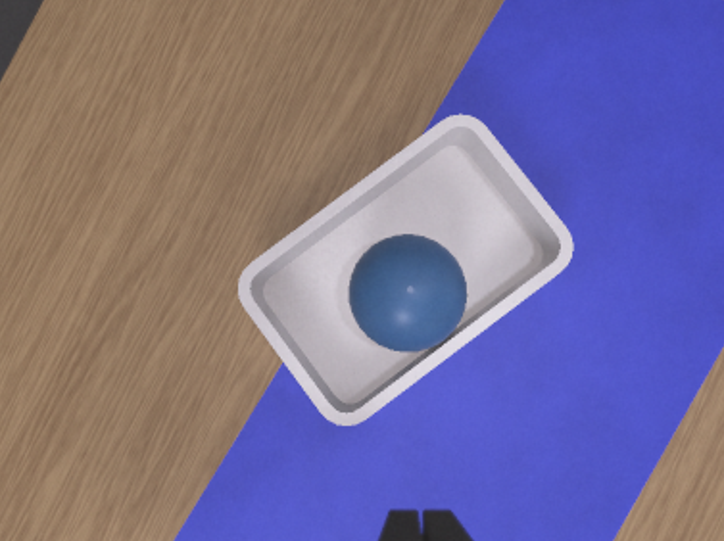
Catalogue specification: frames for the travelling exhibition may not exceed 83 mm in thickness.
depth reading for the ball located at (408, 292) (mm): 275
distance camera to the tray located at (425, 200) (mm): 347
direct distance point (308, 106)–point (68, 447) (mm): 269
